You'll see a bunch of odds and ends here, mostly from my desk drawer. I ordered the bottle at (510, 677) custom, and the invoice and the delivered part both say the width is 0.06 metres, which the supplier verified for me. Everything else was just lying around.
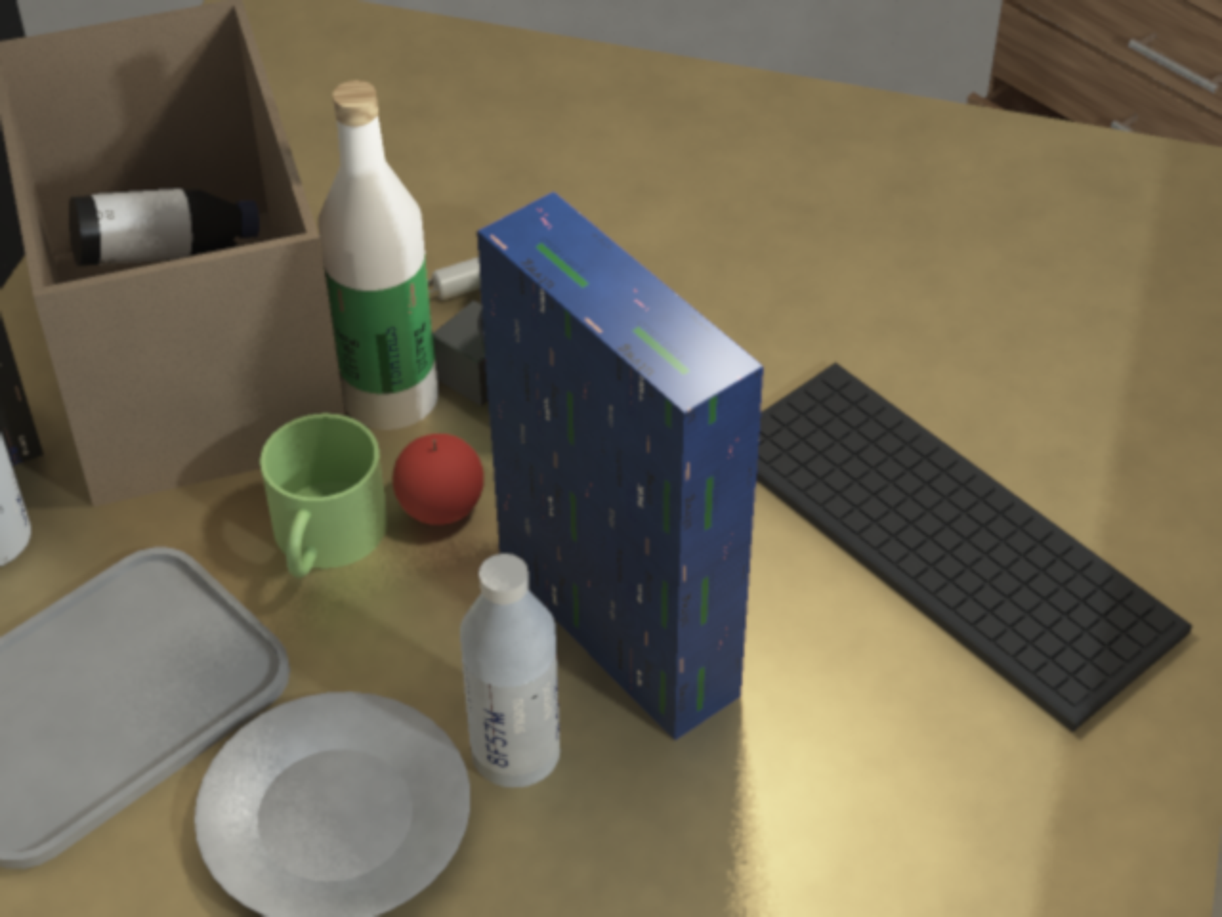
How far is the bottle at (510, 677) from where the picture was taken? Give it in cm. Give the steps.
True size = 6.0 cm (given)
Edges: (464, 672), (555, 668)
Size in the image = √((555 − 464)² + (672 − 668)²) = 91 px
Focal length ≈ 2110 px
Distance from the camera = focal length × true size / size in the image = 2110 × 6.0 / 91 = 139.1 cm
